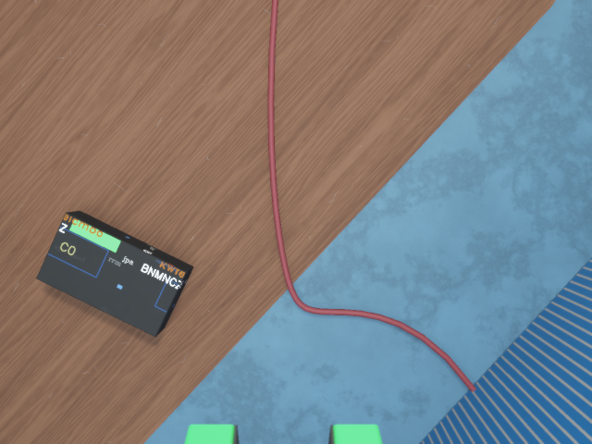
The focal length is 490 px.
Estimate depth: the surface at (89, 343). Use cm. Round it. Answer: 41
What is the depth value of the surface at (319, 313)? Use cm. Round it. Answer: 40
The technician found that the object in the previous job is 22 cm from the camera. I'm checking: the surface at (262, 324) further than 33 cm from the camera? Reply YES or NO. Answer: YES
